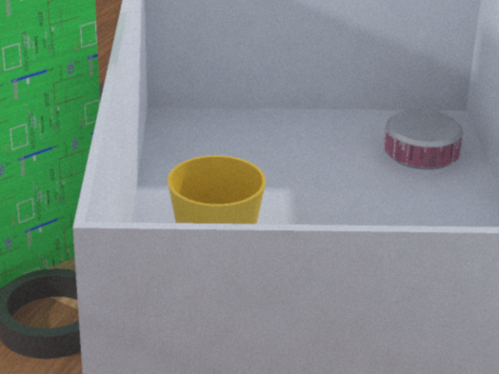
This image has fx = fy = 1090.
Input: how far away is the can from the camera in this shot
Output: 119 cm
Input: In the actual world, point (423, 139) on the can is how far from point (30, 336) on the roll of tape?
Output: 50 cm
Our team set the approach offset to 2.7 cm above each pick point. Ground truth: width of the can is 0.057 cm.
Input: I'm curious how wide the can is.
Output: It looks closer to 8.3 cm, so I'd double-check that 0.057 cm.
